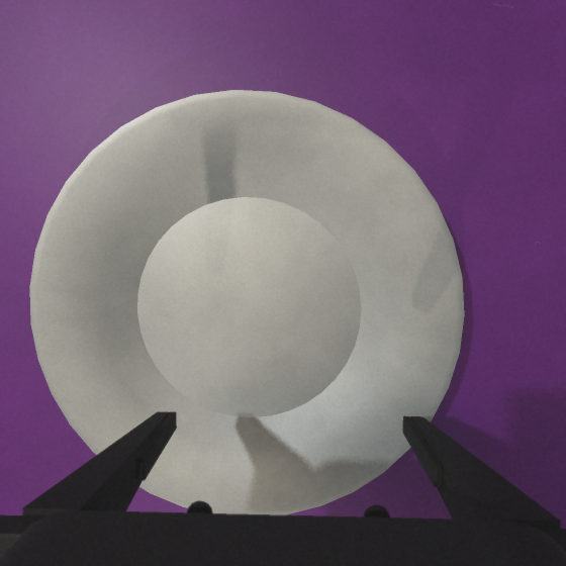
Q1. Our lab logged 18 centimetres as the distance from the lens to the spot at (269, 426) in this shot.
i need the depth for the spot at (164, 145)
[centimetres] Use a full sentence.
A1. Relative to the camera, the spot at (164, 145) sits at a depth of 15.5 centimetres.

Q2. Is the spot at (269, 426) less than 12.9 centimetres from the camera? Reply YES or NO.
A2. NO.

